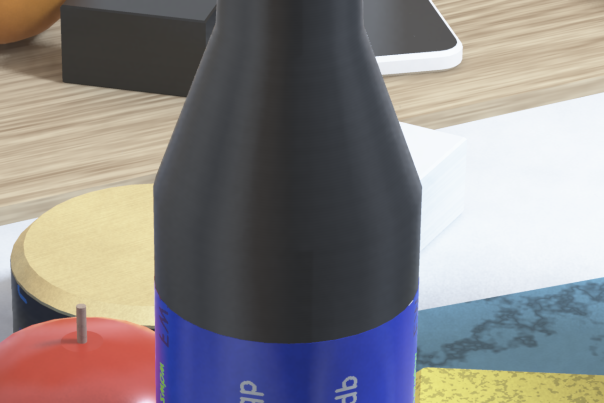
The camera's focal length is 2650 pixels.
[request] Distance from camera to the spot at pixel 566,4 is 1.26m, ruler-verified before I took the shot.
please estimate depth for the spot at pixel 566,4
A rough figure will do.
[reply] 1.26m
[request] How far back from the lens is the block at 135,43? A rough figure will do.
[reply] 1.16m
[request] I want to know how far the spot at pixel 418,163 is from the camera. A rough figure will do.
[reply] 1.05m
